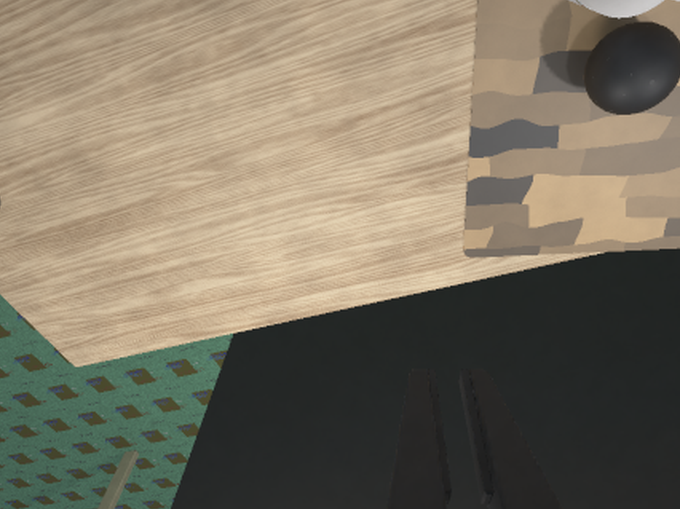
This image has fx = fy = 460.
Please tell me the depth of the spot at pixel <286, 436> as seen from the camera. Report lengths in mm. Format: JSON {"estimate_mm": 820}
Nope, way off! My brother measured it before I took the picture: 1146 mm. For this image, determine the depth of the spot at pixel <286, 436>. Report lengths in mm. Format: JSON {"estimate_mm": 1146}
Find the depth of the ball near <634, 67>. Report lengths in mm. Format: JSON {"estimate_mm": 445}
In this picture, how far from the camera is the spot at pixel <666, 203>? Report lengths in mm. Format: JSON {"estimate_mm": 621}
